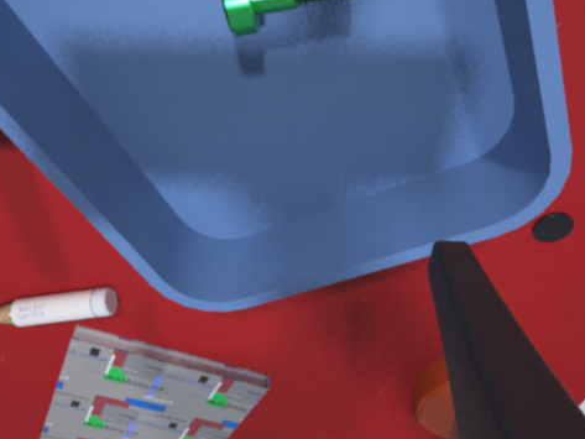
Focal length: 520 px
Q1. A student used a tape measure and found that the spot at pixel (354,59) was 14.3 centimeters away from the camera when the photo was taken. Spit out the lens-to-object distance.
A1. 14.3 centimeters

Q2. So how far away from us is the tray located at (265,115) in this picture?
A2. 15.5 centimeters

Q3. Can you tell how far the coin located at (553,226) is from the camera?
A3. 18.5 centimeters

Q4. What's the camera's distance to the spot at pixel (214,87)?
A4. 14.9 centimeters

